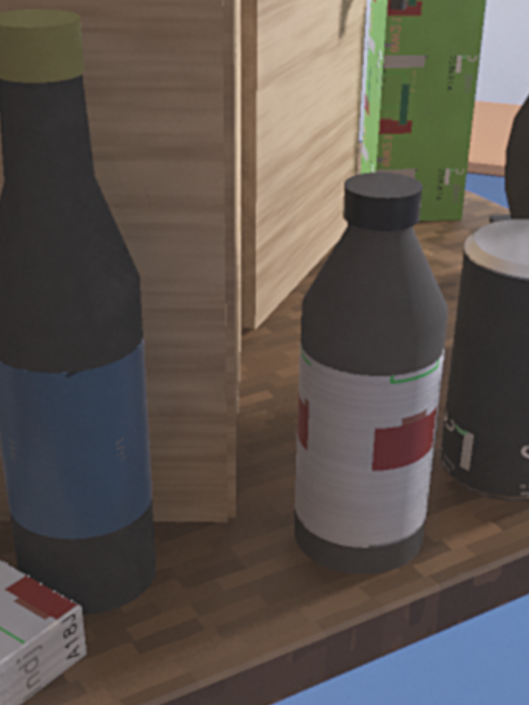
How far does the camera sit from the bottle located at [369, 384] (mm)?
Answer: 430 millimeters
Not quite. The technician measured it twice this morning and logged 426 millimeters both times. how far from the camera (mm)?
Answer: 426 millimeters
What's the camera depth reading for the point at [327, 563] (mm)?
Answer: 472 millimeters
